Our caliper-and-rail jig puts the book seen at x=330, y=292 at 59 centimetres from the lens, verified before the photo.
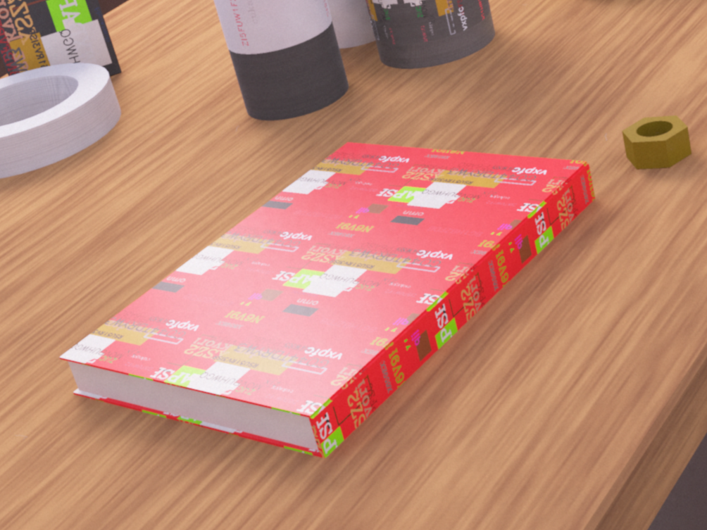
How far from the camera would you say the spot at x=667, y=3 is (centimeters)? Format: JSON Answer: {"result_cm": 83.8}
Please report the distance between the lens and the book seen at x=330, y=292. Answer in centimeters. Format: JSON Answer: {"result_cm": 59}
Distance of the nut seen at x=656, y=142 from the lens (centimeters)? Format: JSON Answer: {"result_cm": 65.2}
